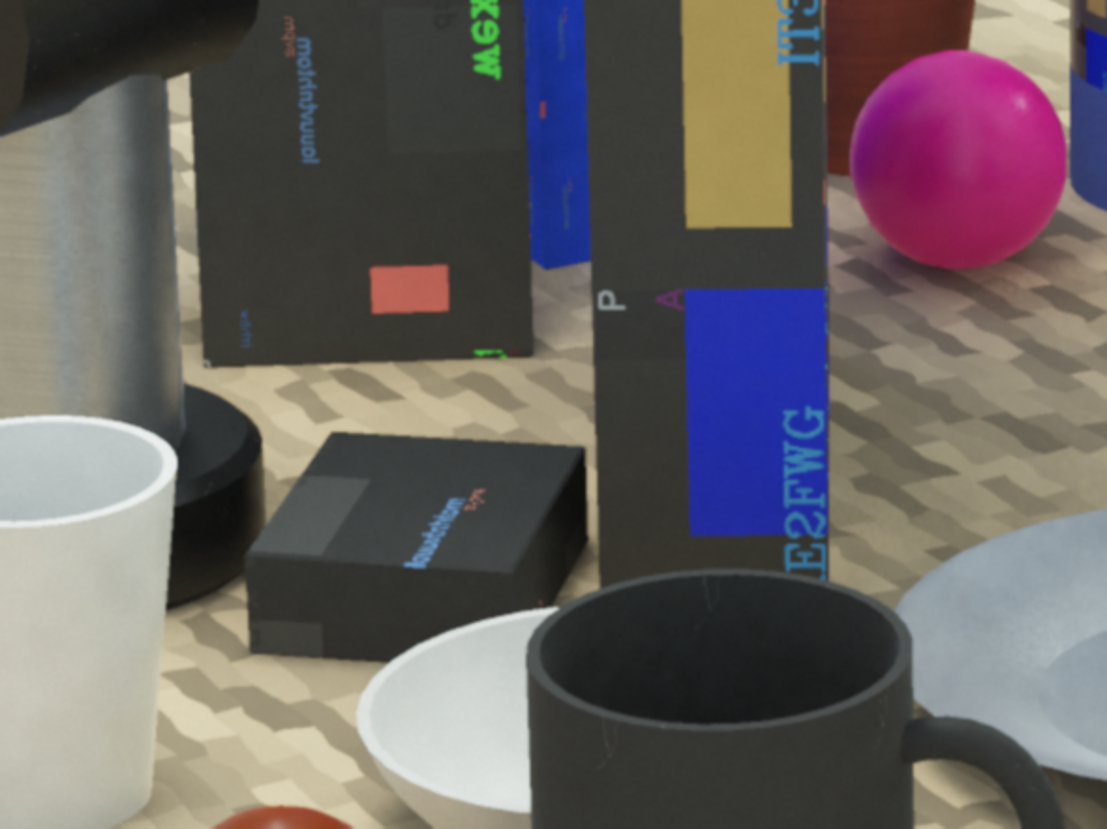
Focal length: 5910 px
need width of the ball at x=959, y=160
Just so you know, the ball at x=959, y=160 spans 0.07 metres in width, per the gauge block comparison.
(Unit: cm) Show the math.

Physical size ≈ 7.0 cm (as stated)
So the width is 7.0 cm.
